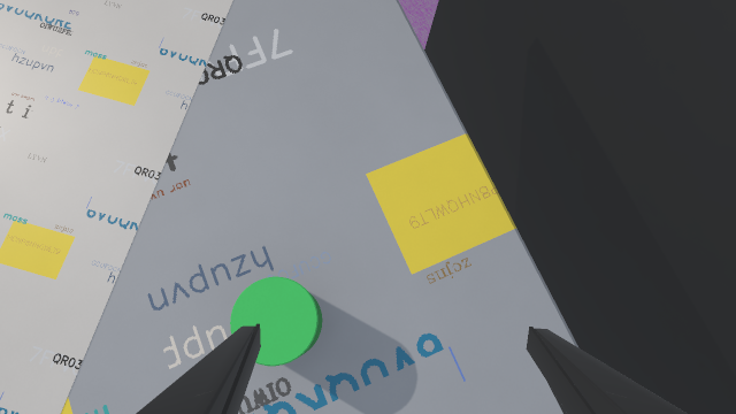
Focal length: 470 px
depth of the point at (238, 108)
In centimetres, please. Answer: 22.4 cm
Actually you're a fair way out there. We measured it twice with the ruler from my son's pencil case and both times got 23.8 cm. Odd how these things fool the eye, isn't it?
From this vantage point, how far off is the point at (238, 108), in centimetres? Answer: 23.8 cm
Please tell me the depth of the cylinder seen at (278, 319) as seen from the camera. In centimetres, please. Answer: 17.8 cm
